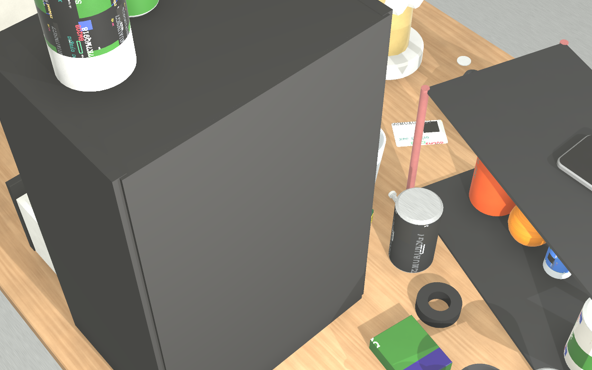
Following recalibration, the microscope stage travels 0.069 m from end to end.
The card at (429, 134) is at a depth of 1.452 m.
